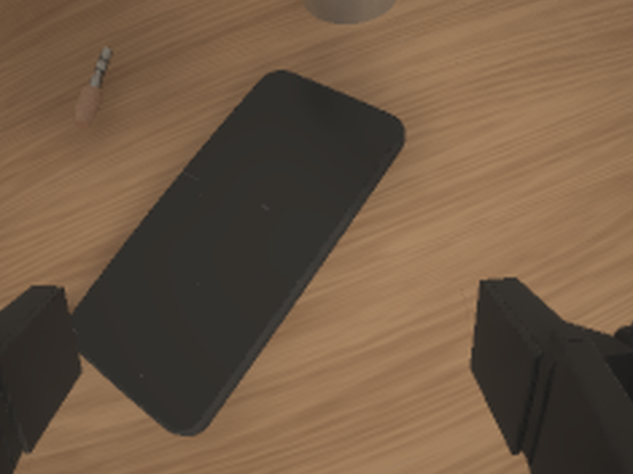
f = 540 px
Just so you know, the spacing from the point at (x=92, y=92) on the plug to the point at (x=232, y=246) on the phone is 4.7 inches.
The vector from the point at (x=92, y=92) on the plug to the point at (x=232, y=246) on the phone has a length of 4.7 inches.
